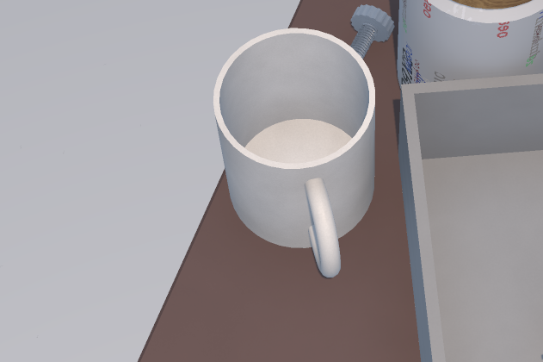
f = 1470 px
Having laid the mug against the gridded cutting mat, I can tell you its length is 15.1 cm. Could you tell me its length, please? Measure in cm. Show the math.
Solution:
Real size ≈ 15.1 cm (as stated)
Answer: 15.1 cm
